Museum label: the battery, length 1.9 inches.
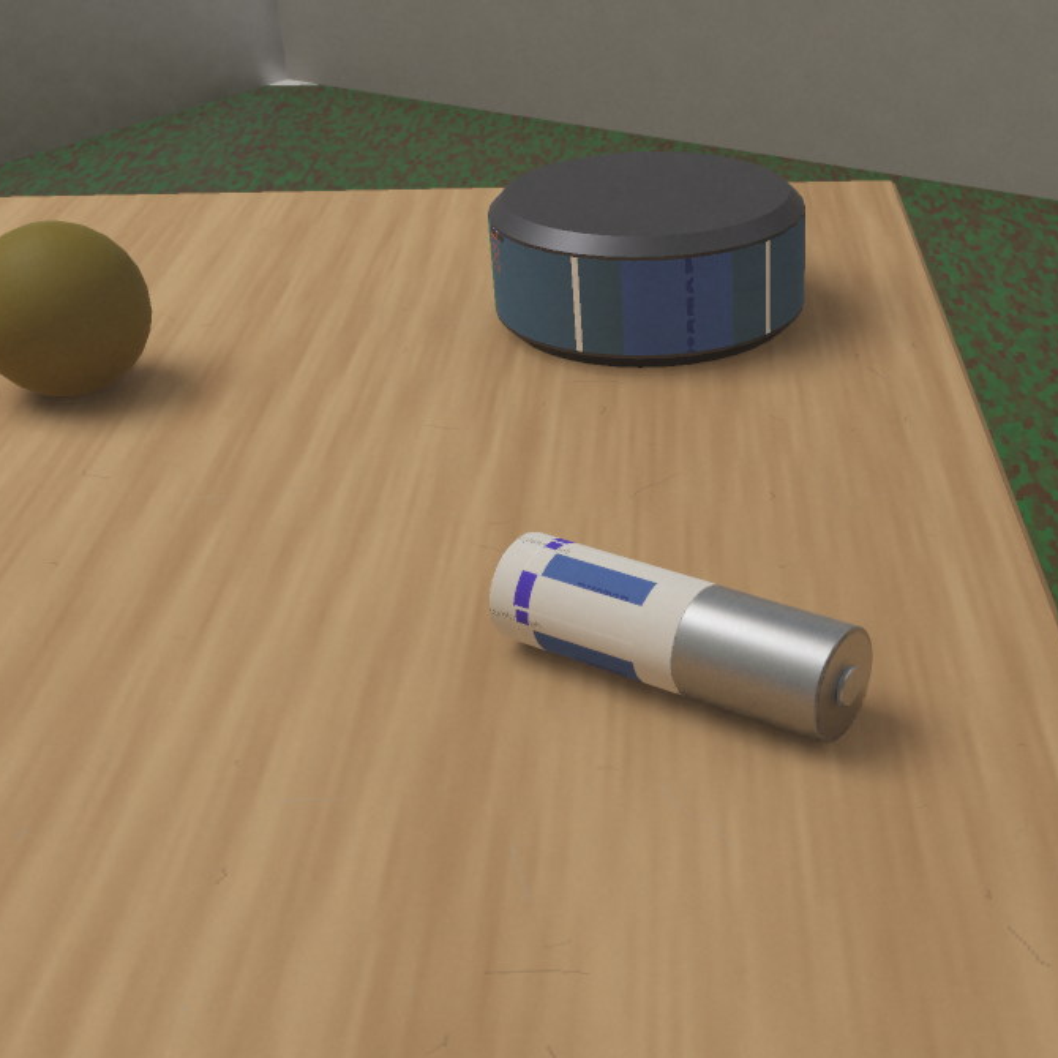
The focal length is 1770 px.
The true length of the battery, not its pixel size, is 1.9 inches.
